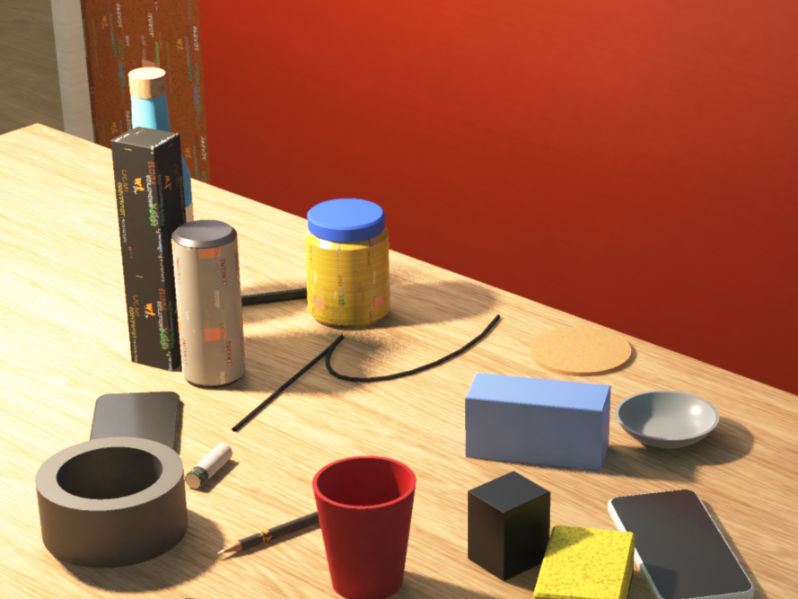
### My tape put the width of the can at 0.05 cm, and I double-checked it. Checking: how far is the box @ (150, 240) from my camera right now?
approx. 1.59 metres

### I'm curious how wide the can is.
0.05 cm can't be right. It looks like about 0.05 metres.

